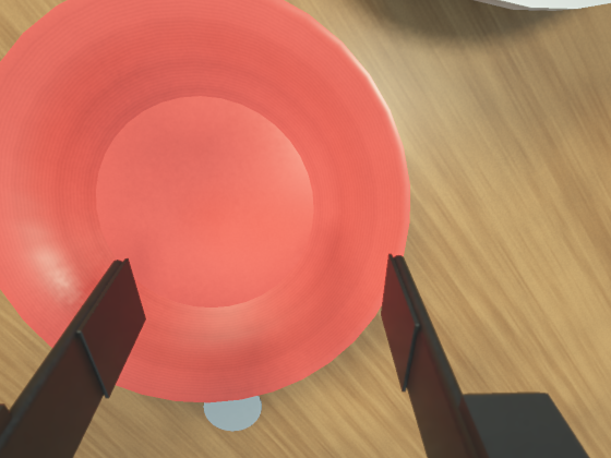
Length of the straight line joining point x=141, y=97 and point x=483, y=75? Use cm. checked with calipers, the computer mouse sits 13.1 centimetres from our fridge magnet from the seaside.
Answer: It's about 12.2 centimetres.
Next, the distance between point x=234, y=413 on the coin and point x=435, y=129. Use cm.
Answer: My estimate is 14.8 centimetres.
